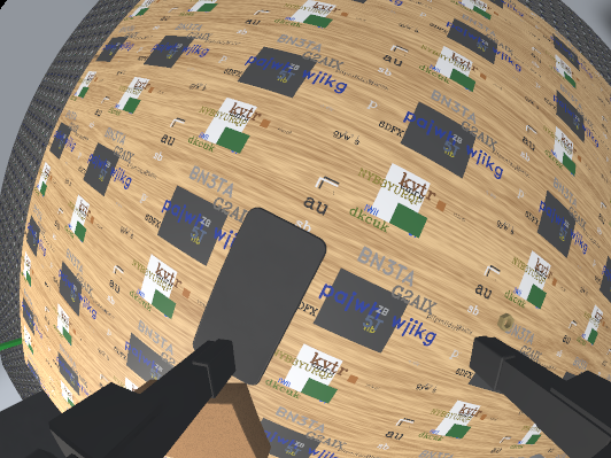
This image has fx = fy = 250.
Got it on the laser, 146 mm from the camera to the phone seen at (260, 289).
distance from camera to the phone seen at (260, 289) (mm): 146
